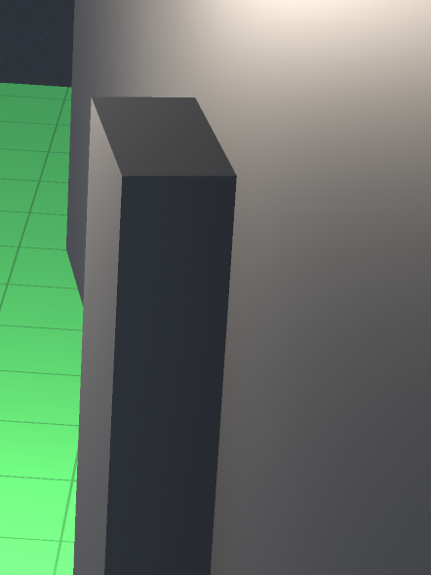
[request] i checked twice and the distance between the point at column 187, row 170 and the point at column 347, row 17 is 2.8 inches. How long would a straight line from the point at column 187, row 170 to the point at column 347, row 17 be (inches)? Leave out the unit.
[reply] 2.8
